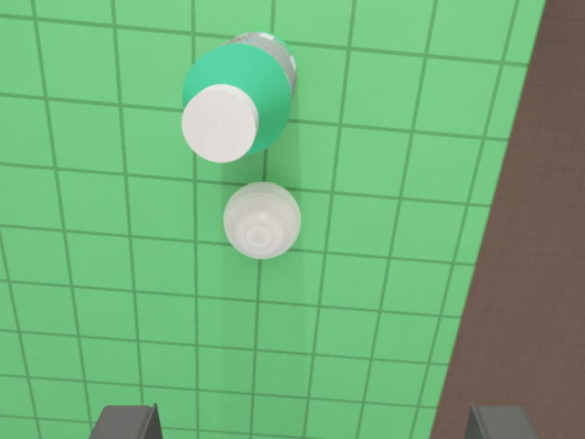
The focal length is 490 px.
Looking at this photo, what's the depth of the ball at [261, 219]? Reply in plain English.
It's 332mm away.
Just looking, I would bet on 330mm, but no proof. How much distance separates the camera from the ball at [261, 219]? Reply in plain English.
I'd estimate 332mm.
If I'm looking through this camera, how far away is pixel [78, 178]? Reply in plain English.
I'd estimate 384mm.
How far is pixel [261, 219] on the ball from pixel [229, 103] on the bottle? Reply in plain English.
My estimate is 144mm.
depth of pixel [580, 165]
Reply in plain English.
Estimated at 1079mm.
